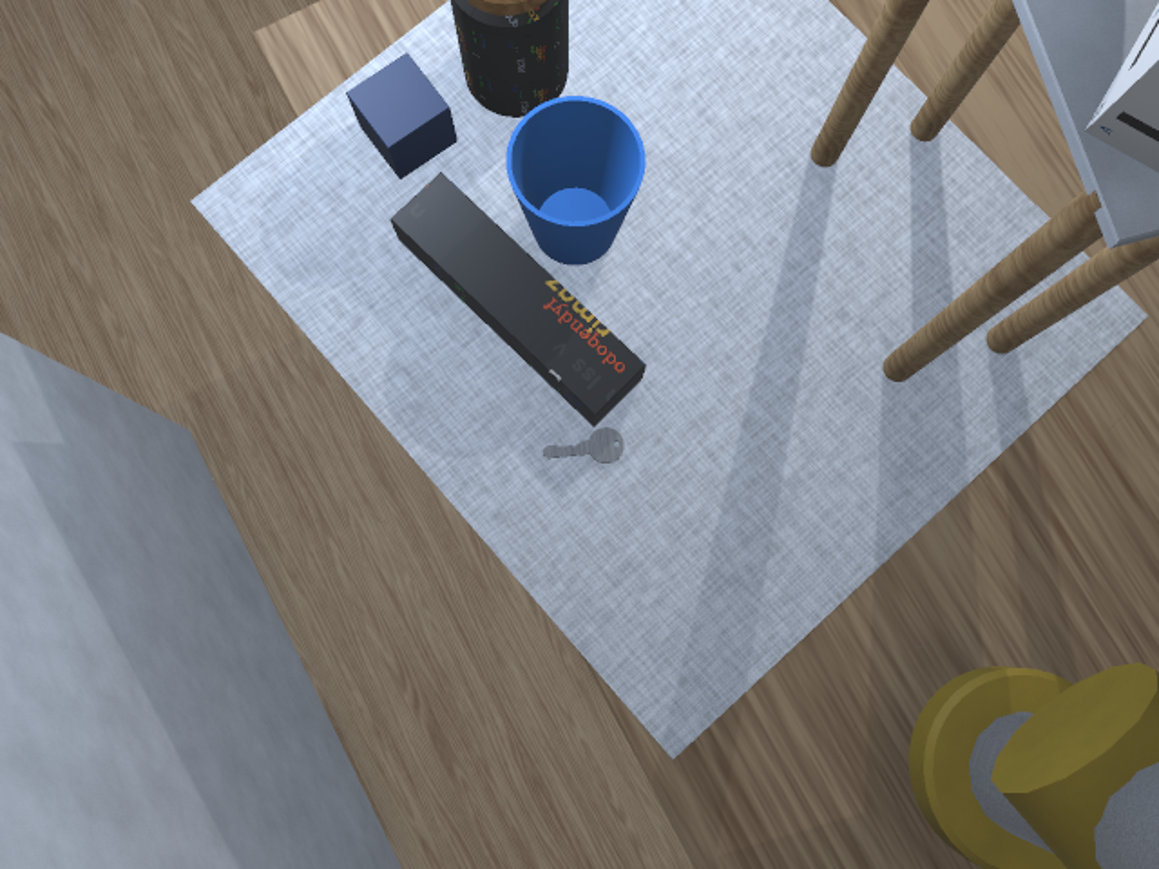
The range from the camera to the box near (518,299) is 25.3 inches.
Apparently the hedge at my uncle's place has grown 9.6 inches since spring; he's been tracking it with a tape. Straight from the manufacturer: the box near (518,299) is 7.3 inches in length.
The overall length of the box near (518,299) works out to 7.3 inches.
